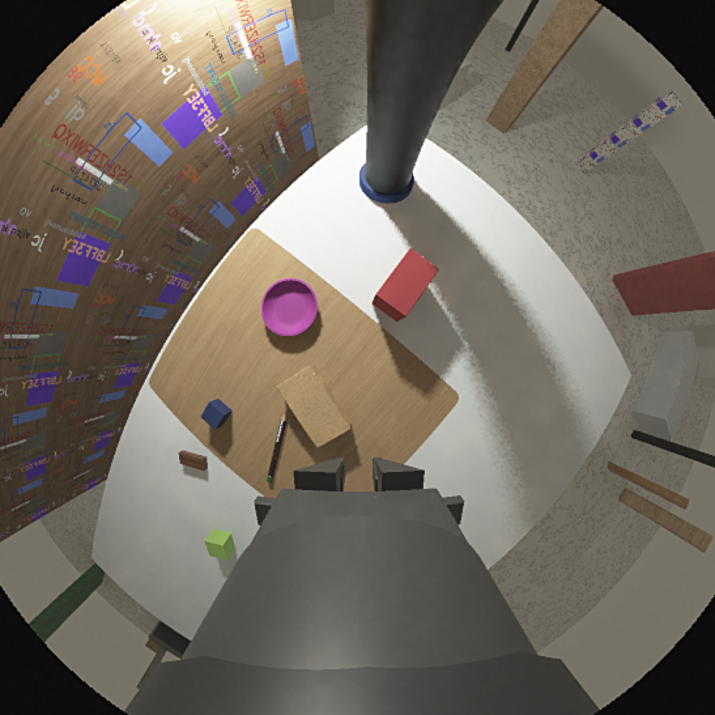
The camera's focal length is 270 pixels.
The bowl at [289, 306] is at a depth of 37.5 cm.
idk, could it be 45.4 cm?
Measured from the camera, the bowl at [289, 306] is 37.5 cm away.
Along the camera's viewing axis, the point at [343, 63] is 99.4 cm out.
